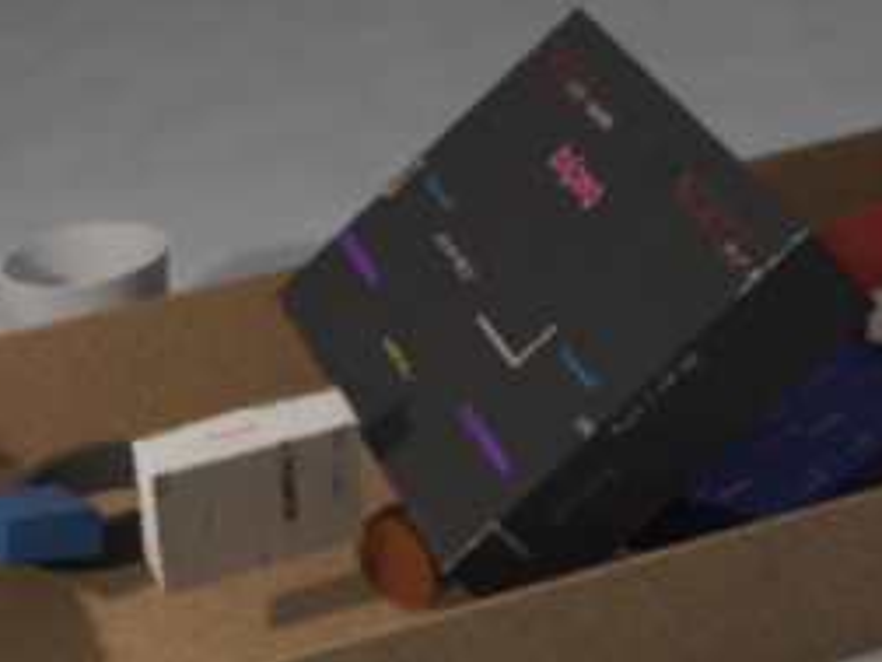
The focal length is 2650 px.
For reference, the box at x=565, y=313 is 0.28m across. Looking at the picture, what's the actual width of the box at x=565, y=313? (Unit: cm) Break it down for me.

Physical size = 28.0 cm (given)
So the width is 28.0 cm.
